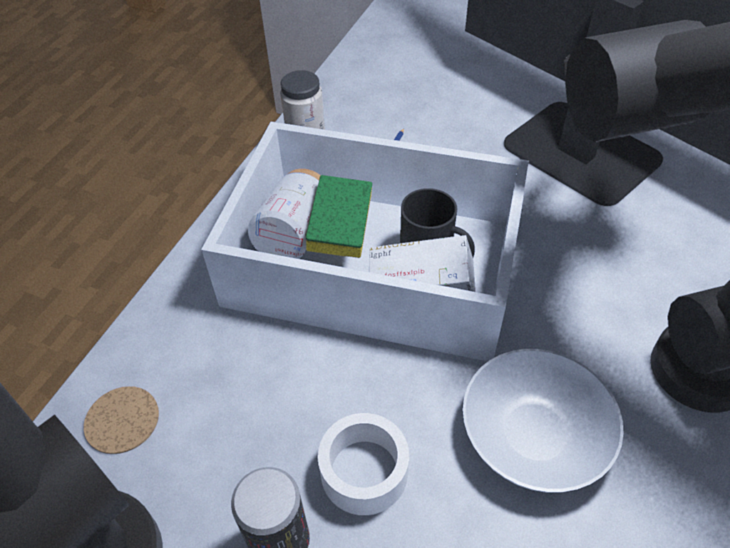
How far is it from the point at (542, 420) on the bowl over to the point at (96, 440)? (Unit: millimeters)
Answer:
538
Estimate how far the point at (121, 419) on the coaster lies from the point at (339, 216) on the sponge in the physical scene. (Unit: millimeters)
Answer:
372
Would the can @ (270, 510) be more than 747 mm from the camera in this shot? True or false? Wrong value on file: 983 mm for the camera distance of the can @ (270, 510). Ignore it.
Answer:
False
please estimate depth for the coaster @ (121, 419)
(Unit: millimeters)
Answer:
834
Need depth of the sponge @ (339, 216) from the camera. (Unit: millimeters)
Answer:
895
